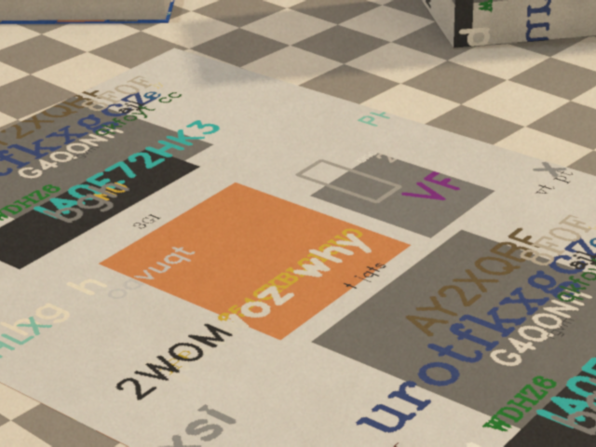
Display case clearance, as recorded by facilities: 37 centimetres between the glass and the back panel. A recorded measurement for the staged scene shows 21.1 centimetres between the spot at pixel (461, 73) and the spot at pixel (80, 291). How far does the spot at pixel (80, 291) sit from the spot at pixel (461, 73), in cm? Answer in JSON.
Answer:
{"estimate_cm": 21.1}
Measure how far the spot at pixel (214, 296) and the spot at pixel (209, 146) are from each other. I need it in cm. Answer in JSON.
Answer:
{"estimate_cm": 10.4}
